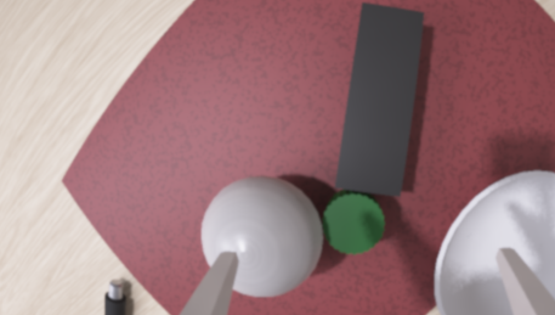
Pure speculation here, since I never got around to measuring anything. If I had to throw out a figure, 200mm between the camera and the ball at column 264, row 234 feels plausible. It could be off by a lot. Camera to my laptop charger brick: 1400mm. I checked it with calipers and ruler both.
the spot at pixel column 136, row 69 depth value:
241mm
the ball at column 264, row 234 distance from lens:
157mm
